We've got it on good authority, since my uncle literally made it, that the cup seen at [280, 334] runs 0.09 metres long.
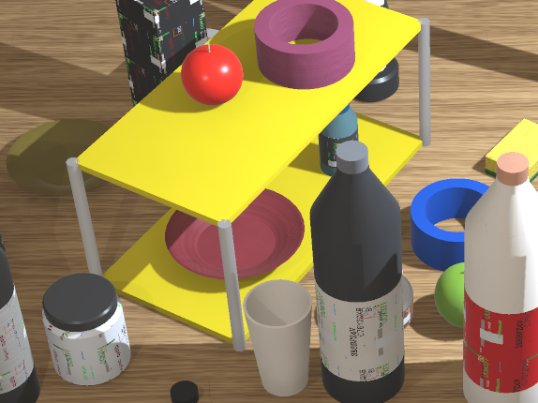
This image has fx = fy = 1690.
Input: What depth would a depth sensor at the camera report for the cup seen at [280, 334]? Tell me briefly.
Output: 1.23 metres from the camera.
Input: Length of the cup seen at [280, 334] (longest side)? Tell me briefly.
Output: 0.09 metres end to end.
